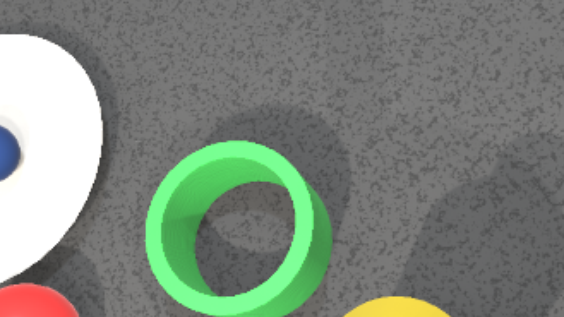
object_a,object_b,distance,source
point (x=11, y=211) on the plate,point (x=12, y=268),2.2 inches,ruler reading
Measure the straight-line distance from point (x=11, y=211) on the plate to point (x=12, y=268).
2.2 inches
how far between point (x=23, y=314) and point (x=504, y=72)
14 inches
